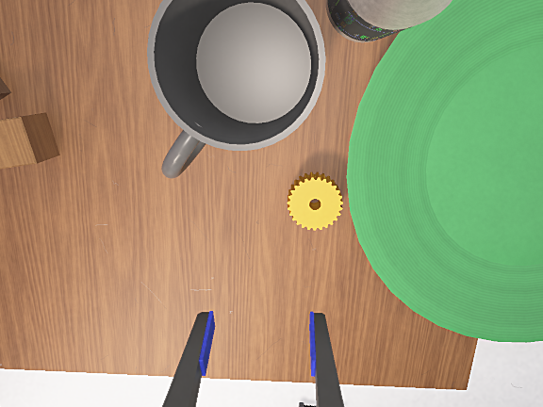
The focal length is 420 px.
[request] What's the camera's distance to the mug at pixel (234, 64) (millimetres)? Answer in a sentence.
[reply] Measured from the camera, the mug at pixel (234, 64) is 271mm away.
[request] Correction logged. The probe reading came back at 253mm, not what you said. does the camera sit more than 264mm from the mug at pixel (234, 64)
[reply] No
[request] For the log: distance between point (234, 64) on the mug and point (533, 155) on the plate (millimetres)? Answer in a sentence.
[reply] Point (234, 64) on the mug and point (533, 155) on the plate are 196mm apart.
